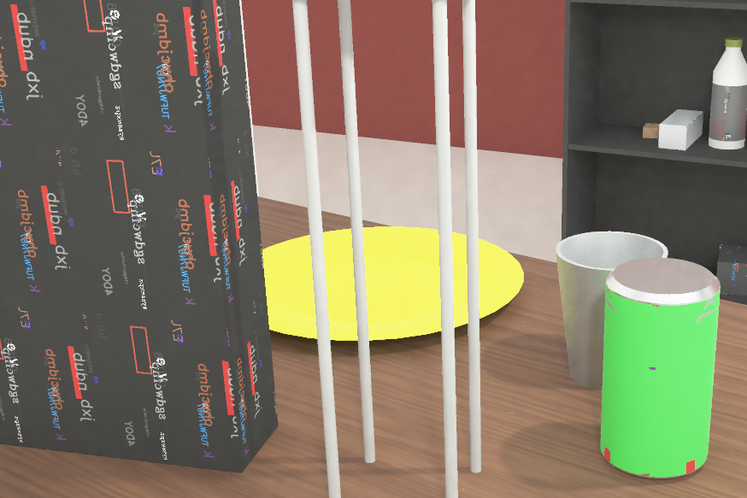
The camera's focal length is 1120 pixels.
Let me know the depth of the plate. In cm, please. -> Roughly 97.1 cm
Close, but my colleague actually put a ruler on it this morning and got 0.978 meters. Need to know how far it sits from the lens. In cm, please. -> 97.8 cm
